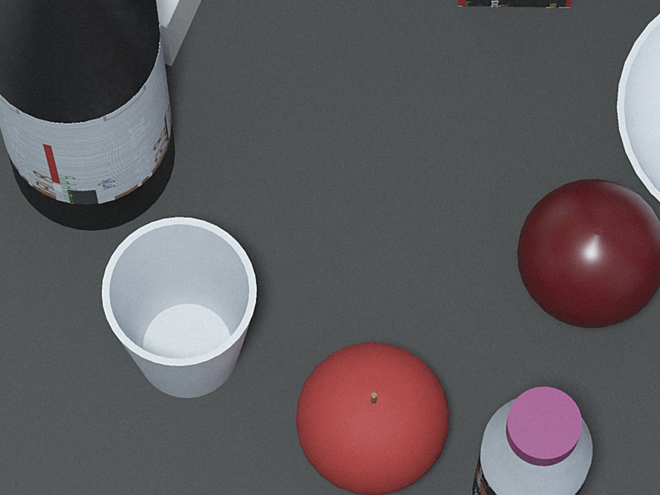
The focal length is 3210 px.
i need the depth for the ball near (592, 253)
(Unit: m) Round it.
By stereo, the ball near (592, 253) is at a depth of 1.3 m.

1.3 m, as you mentioned.

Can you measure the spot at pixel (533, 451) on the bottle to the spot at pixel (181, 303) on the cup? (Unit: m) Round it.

It comes to 0.2 m.

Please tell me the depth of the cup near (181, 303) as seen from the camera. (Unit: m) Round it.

1.4 m from the camera.

